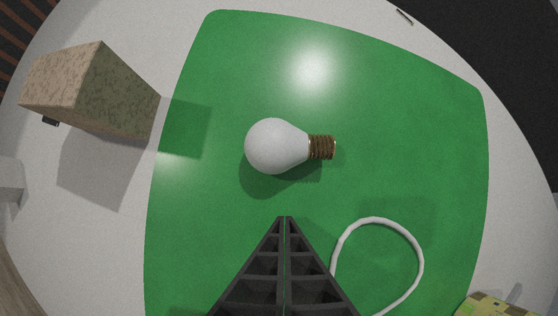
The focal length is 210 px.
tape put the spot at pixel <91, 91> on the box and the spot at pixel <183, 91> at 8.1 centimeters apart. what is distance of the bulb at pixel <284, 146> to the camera 11.3 centimeters.
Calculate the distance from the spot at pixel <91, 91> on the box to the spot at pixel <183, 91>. 8.1 centimeters.
